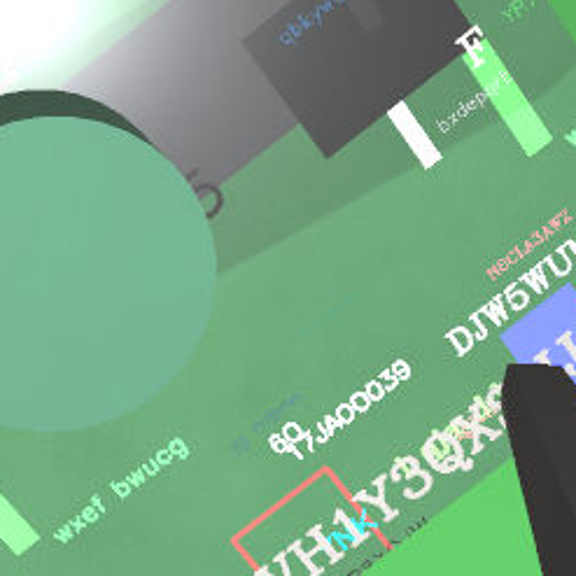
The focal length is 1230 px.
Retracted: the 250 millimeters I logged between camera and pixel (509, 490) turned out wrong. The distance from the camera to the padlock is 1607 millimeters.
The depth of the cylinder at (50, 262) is 196 millimeters.
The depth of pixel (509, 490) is 302 millimeters.
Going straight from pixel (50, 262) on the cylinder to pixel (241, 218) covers 57 millimeters.
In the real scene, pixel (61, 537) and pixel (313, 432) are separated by 56 millimeters, point to point.
